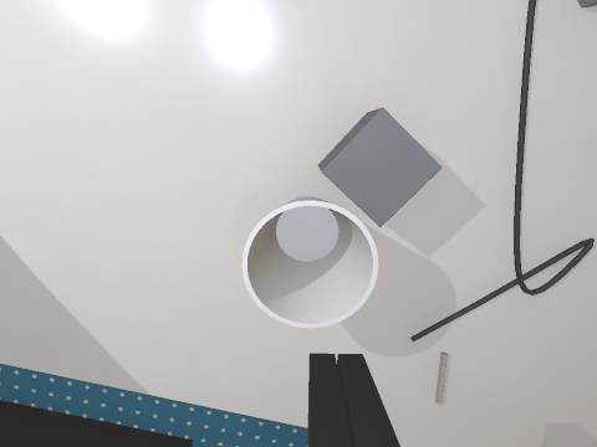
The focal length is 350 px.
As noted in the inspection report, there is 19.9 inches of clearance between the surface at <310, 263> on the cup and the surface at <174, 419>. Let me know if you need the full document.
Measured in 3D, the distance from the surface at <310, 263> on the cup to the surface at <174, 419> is 19.9 inches.
